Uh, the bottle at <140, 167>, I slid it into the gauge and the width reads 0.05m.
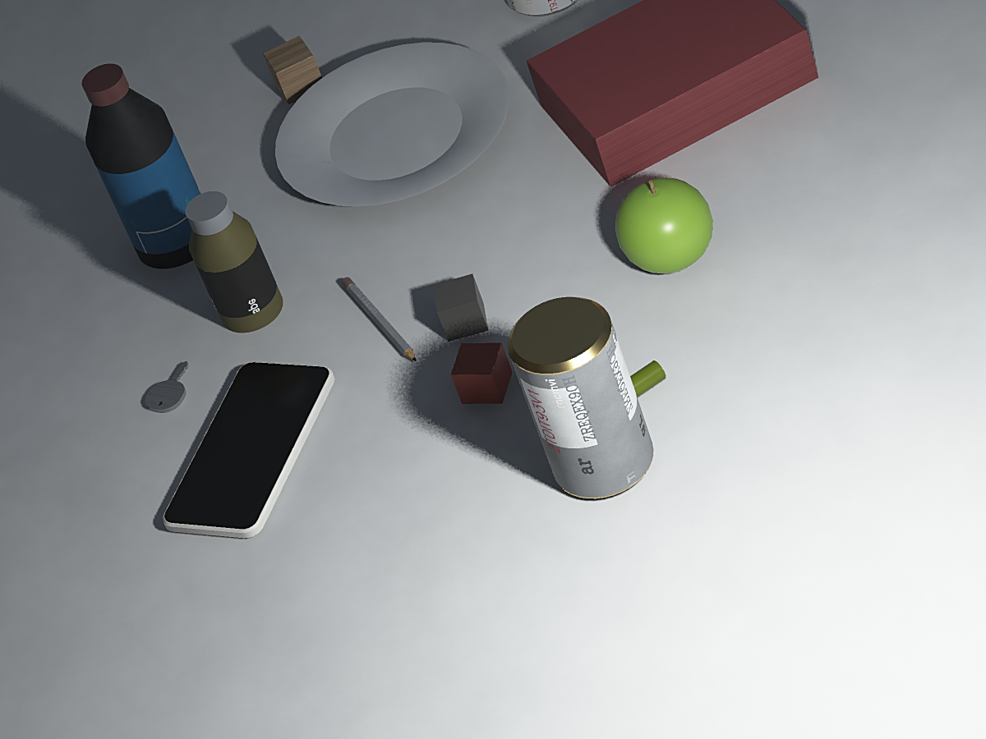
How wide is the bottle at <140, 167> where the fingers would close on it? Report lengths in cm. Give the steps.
Real size ≈ 5.0 cm (given)
There's nothing to calculate: the width is 5.0 cm.
